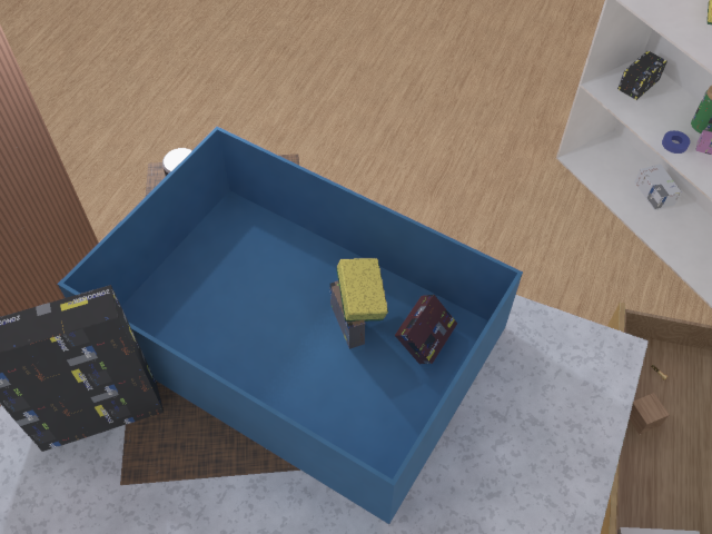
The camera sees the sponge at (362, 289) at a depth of 1.27 m.
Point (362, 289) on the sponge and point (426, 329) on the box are 0.13 m apart.
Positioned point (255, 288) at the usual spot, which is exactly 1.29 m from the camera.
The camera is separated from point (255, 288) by 1.29 m.
